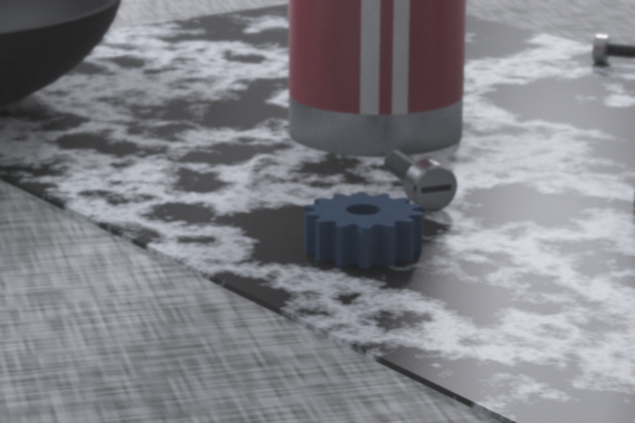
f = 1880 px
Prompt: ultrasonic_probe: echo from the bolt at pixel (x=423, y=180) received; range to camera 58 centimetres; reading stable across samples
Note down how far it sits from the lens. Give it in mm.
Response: Using the given value, 580 millimeters.

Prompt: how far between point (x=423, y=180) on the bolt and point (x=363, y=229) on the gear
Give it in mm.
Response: I get 55 millimeters.

